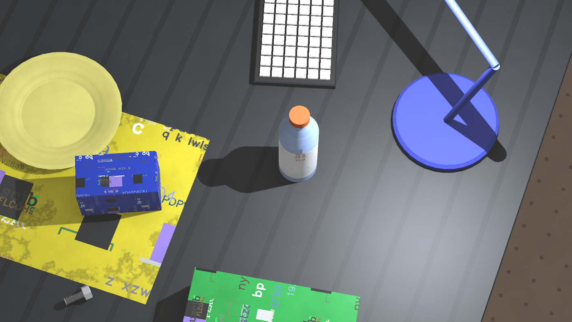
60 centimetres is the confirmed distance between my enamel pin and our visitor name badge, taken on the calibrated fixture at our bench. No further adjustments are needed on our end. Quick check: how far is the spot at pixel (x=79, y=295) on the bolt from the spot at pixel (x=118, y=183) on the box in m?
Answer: I get 0.18m.
